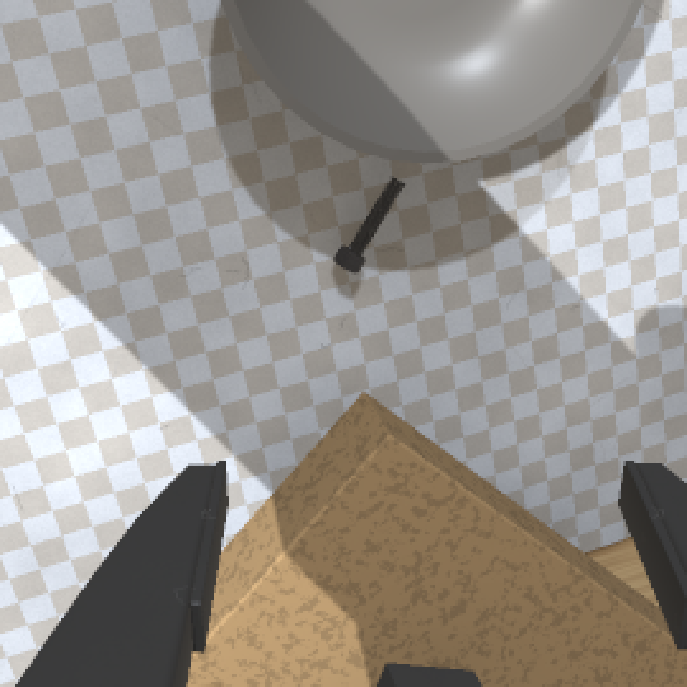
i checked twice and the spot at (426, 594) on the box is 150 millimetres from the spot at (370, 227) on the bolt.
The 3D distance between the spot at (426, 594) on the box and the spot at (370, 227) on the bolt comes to 150 millimetres.
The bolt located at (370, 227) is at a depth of 357 millimetres.
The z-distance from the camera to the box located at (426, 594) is 397 millimetres.
